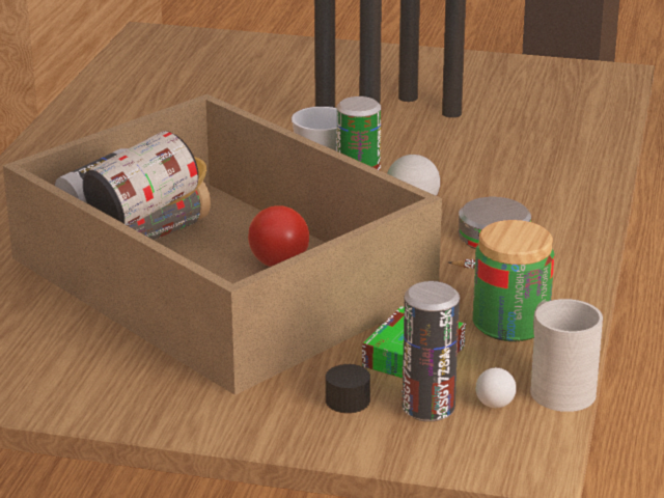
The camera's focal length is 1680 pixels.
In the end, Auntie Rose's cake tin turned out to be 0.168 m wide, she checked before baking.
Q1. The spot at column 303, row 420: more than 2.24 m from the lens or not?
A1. nope

